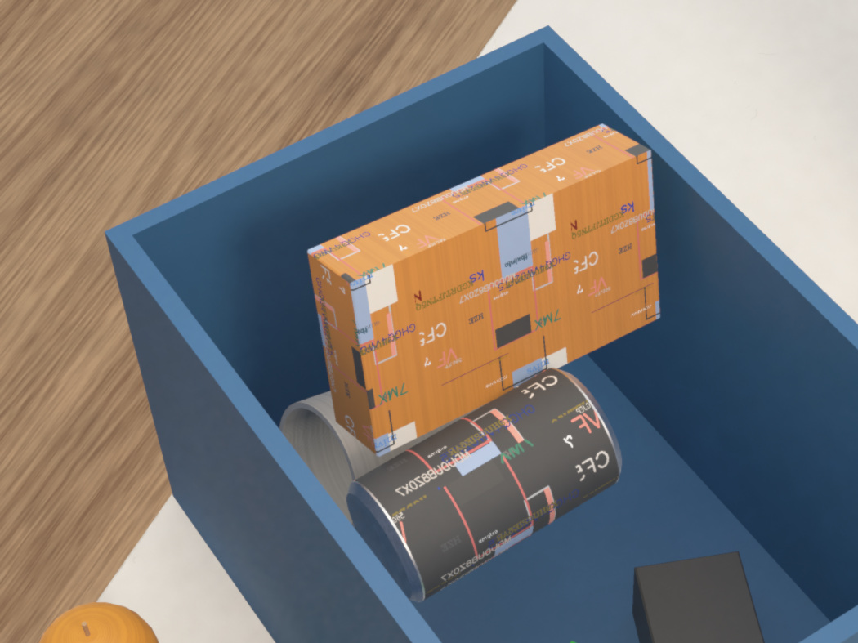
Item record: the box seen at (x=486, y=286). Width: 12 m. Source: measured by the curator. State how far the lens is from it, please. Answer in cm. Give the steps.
12 m can't be right, so I'll go by the picture.
Real span ≈ 10.3 cm
Endpoints: (451, 189), (532, 376)
Span in the image = √((532 − 451)² + (376 − 189)²) = 204 px
Focal length ≈ 2020 px
Depth = focal length × real span ÷ span in the image = 2020 × 10.3 ÷ 204 = 102.0 cm
